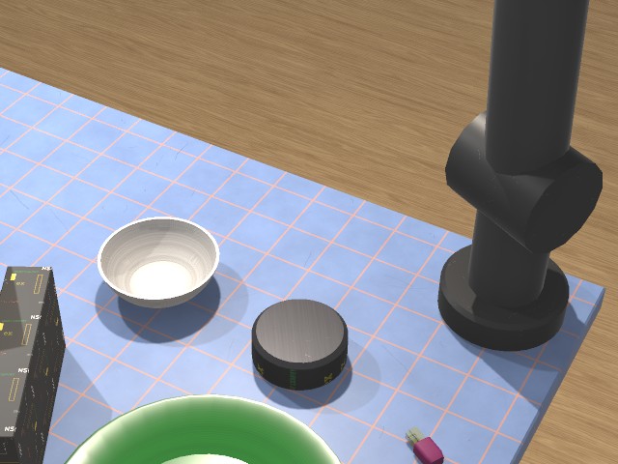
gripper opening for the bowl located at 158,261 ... 0.111 meters
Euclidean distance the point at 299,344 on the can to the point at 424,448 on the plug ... 0.141 meters
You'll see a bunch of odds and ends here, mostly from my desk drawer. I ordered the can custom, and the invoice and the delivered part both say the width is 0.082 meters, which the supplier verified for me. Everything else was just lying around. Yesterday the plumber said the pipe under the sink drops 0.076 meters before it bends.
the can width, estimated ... 0.082 meters
